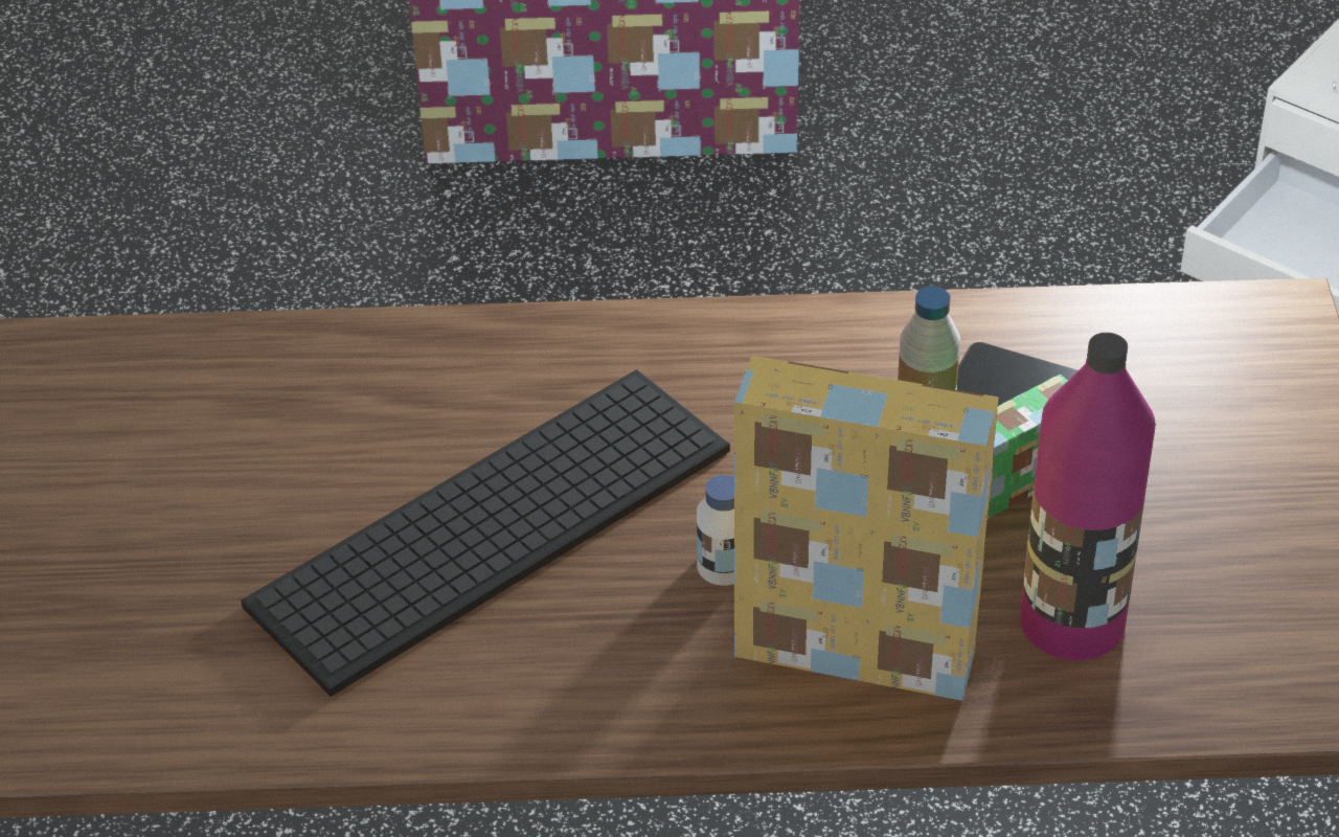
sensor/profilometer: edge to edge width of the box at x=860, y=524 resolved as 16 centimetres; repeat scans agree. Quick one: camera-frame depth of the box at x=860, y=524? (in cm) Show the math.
Actual size = 16.0 cm (as stated)
Edges: (734, 516), (984, 540)
Size in the image = √((984 - 734)² + (540 - 516)²) = 251 px
Focal length ≈ 2690 px
Depth = focal length × actual size / size in the image = 2690 × 16.0 / 251 = 171.5 cm
